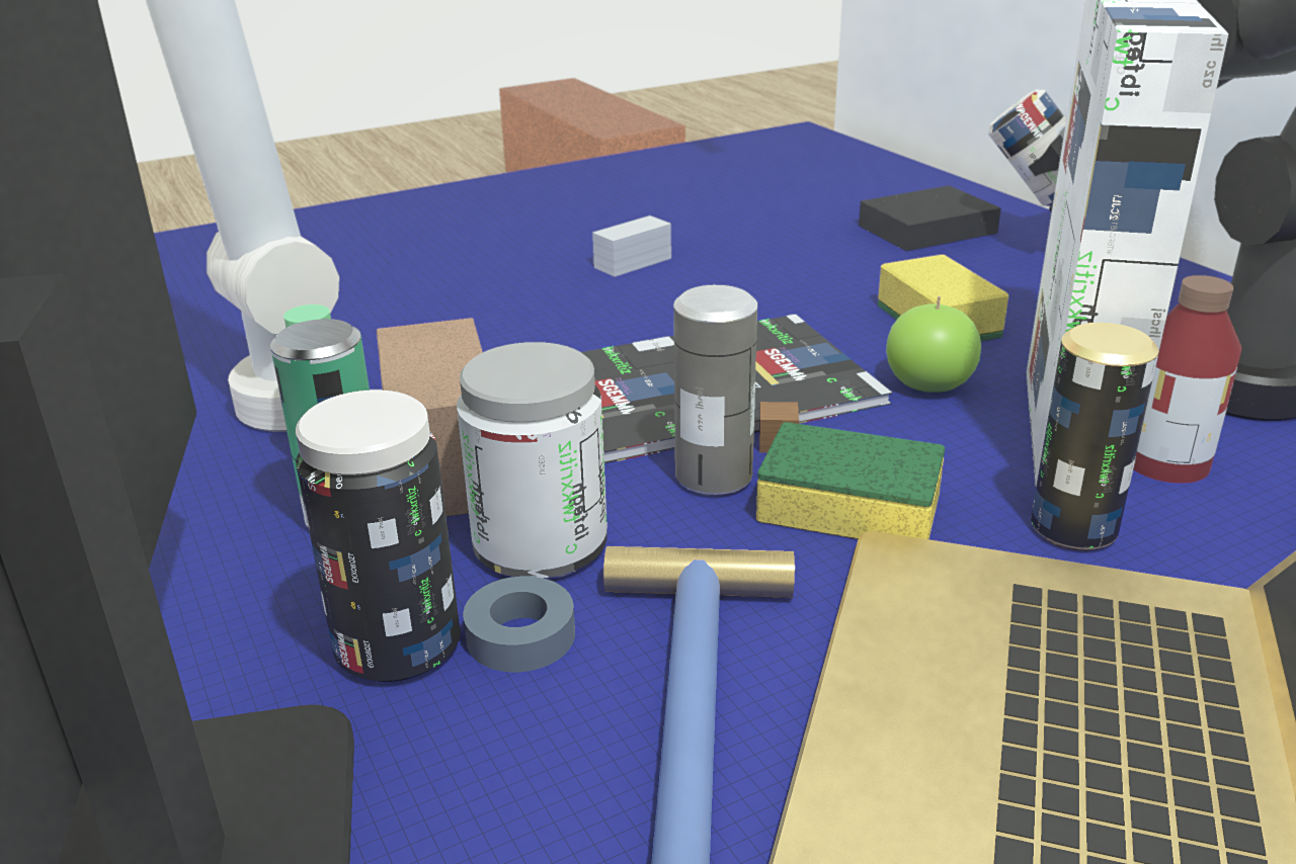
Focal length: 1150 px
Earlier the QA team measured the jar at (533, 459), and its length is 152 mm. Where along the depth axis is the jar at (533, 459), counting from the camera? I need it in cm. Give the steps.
Actual size = 15.2 cm (as stated)
Endpoints: (525, 343), (538, 576)
Apparent size = √((538 - 525)² + (576 - 343)²) = 233 px
Depth = focal length · actual size / apparent size = 1150 · 15.2 / 233 = 75.0 cm
